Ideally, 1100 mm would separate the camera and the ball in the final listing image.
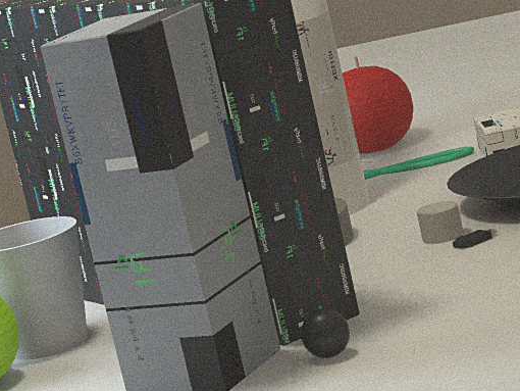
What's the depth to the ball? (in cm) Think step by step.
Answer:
Physical size ≈ 2.8 cm
Endpoints: (301, 333), (349, 333)
Size in pixels = 349 − 301 = 48 px
Focal length ≈ 2040 px
Depth = focal length × physical size ÷ size in pixels = 2040 × 2.8 ÷ 48 = 119.0 cm
